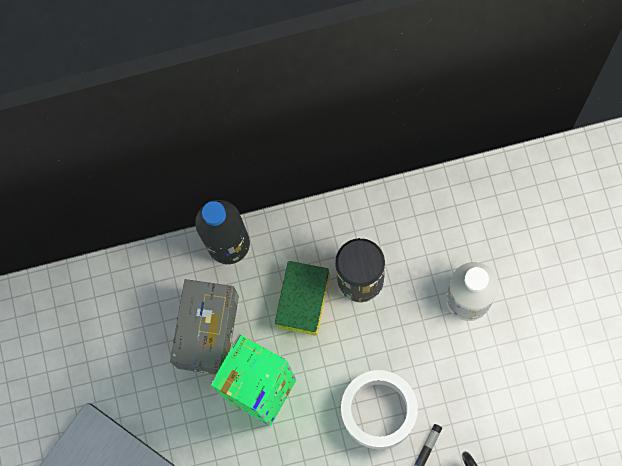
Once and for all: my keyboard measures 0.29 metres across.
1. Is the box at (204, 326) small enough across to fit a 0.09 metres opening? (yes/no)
yes
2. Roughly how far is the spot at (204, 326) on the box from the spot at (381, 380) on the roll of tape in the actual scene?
About 0.25 metres, straight-line.
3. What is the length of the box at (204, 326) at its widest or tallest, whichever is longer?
0.12 metres or so.
